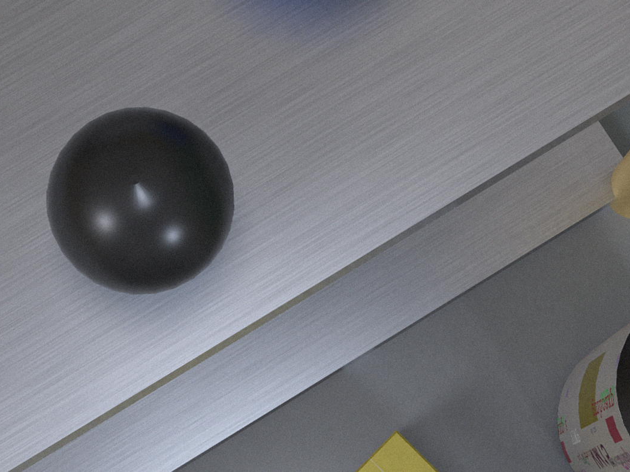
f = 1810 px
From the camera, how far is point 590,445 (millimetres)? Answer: Roughly 624 mm from the viewpoint.
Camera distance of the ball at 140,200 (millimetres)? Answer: Close to 390 mm.
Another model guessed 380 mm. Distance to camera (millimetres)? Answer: That's 390 mm.
